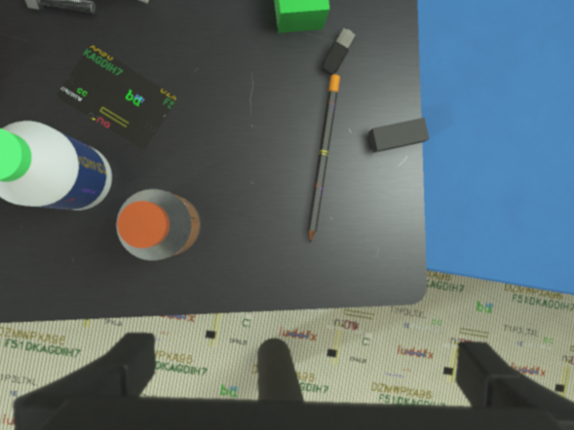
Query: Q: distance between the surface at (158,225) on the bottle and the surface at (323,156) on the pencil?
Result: 17.2 centimetres
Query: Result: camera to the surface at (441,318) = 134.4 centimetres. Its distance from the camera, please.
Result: 134.4 centimetres
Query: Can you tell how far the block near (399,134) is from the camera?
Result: 41.9 centimetres
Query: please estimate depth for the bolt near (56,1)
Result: 40.7 centimetres
